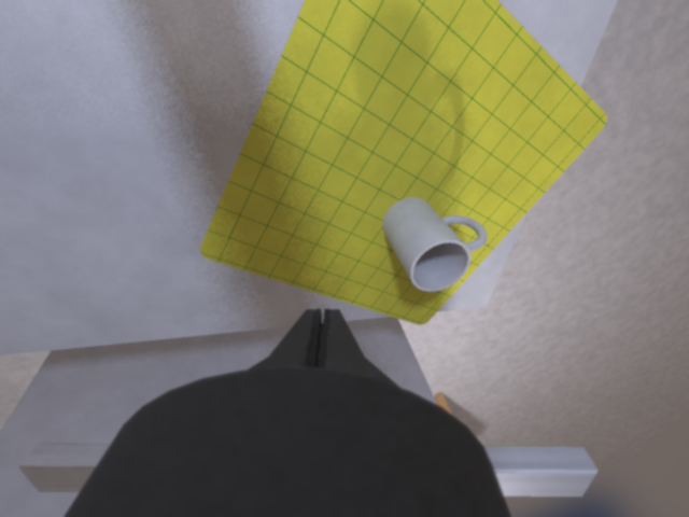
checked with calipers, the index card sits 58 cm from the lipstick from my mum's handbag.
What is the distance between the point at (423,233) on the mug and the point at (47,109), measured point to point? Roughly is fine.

about 35 cm

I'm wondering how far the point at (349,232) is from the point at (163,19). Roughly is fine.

about 26 cm

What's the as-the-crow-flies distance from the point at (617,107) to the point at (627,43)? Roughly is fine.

about 25 cm

